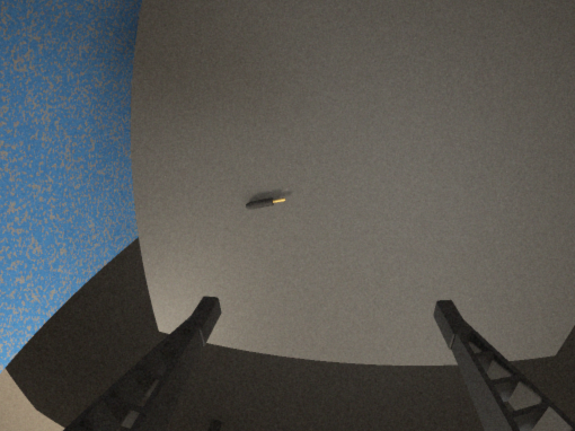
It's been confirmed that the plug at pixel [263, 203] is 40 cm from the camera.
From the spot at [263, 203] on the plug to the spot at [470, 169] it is 28.8 cm.
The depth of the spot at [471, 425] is 167.5 cm.
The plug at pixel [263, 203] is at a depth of 40 cm.
